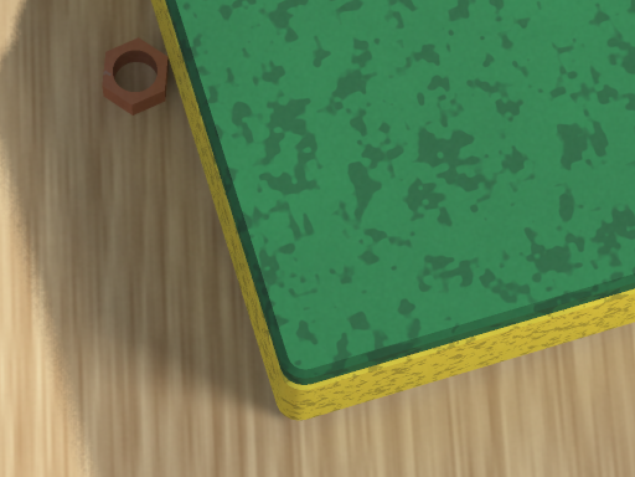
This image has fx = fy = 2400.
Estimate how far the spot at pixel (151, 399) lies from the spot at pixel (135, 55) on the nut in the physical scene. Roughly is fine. 5 cm
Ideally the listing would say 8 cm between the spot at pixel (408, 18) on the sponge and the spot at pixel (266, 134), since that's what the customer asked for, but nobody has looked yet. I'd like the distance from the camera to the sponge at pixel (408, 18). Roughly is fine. 34 cm
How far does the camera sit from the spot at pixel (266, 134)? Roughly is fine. 34 cm
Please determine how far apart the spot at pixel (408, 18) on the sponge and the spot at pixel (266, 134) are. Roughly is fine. 3 cm
